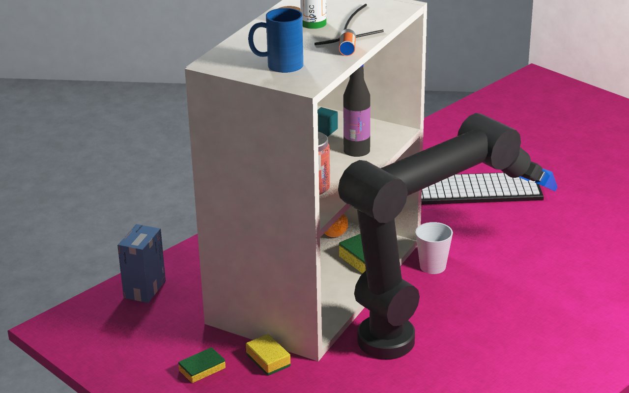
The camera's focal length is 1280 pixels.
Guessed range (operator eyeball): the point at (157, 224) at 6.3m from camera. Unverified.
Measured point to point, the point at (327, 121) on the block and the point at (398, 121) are 0.2m apart.
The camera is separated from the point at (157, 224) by 4.8m.
